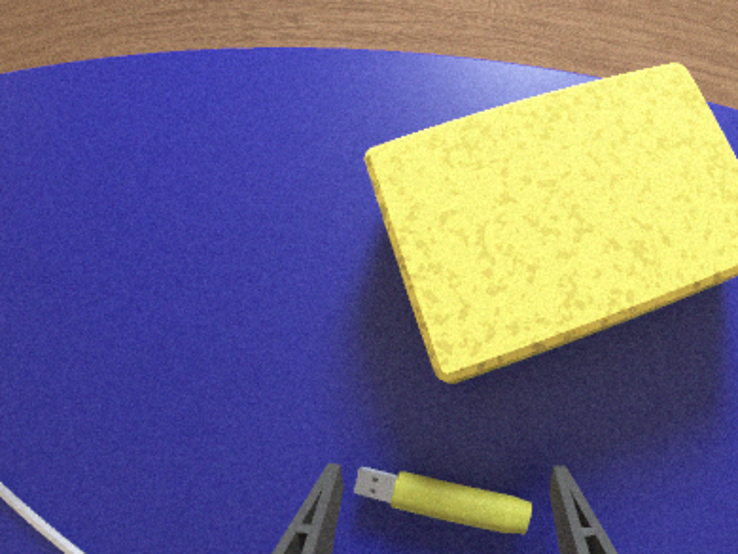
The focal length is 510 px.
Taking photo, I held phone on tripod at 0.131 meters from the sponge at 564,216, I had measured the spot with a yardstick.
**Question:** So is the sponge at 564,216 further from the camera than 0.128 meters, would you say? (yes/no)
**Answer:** yes

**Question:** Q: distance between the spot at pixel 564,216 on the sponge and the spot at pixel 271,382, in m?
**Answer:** 0.113 meters

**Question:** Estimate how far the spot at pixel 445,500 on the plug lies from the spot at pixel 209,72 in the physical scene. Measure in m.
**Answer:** 0.201 meters

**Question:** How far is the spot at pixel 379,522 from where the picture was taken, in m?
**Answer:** 0.16 meters

